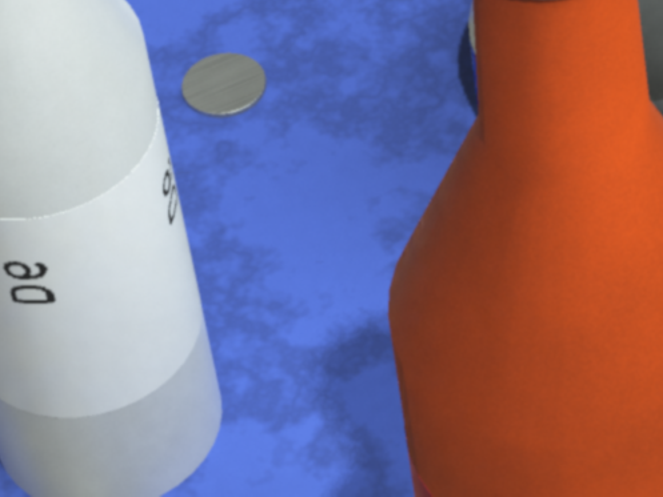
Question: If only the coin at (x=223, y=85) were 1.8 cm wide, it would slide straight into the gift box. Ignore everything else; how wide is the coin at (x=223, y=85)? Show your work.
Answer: Distance from the camera ≈ 94.7 cm
Edges: (182, 85), (266, 85)
Size in pixels = 266 − 182 = 84 px
Focal length ≈ 3280 px
Physical size = distance from the camera × size in pixels ÷ focal length = 94.7 × 84 ÷ 3280 = 2.4 cm
